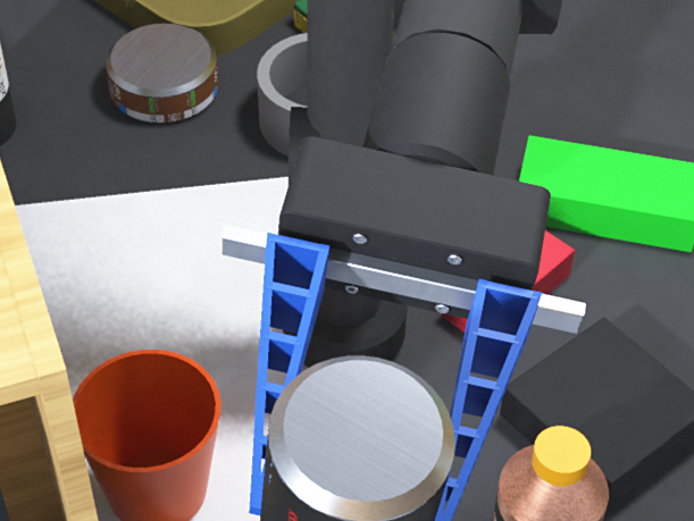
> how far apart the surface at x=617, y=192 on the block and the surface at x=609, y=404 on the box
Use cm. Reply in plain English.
Straight-line distance, the surface at x=617, y=192 on the block to the surface at x=609, y=404 on the box: 18.6 centimetres.
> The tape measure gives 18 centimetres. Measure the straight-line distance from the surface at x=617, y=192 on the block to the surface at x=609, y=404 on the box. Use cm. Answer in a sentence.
Measured in 3D, the distance from the surface at x=617, y=192 on the block to the surface at x=609, y=404 on the box is 18 centimetres.
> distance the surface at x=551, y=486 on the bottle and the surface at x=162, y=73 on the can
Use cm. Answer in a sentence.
The distance from the surface at x=551, y=486 on the bottle to the surface at x=162, y=73 on the can is 47.2 centimetres.
